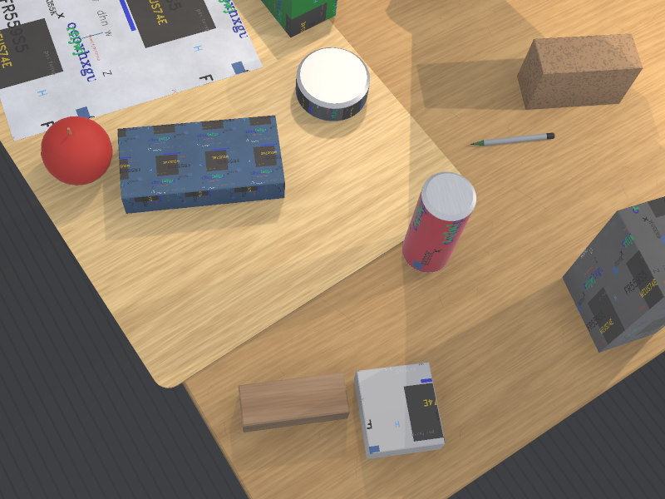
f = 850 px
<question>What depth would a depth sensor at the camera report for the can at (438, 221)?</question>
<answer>80.8 cm, roughly.</answer>
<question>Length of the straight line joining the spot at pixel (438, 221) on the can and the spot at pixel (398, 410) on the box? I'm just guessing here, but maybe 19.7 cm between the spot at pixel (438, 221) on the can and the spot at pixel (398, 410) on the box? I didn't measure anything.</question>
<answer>It comes to 18.8 cm.</answer>
